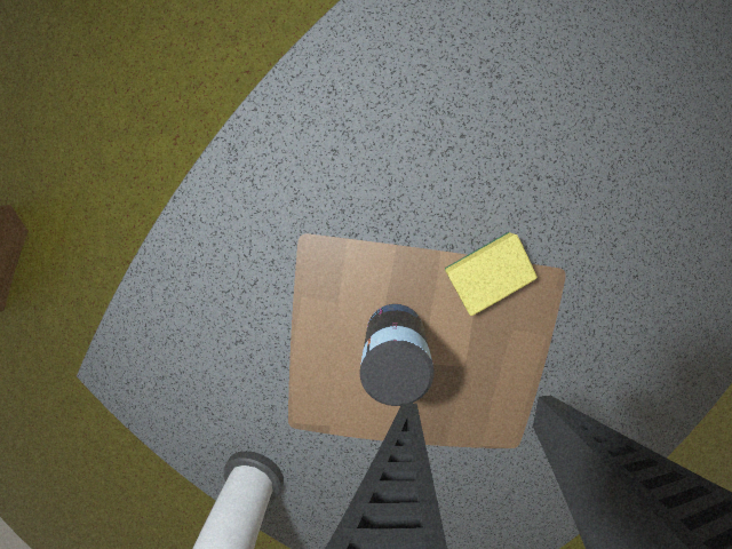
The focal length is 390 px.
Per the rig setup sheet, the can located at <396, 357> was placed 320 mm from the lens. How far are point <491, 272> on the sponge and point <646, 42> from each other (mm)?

386 mm

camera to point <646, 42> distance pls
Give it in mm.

345 mm

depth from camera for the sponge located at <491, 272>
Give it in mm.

392 mm

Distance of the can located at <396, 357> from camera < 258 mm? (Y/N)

N

